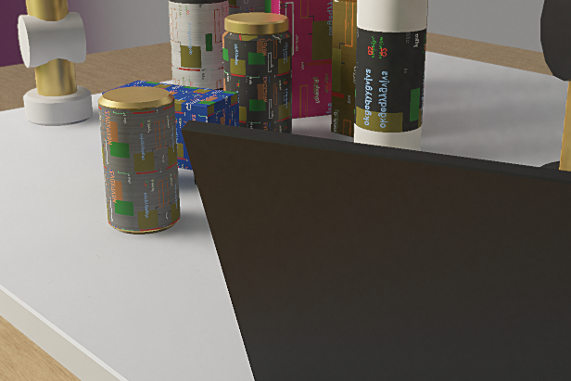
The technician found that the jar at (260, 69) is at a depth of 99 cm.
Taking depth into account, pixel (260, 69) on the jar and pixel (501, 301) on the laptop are 63 cm apart.
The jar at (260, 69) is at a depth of 99 cm.
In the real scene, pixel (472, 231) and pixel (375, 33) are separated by 56 cm, point to point.
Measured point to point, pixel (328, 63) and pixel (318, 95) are 4 cm apart.
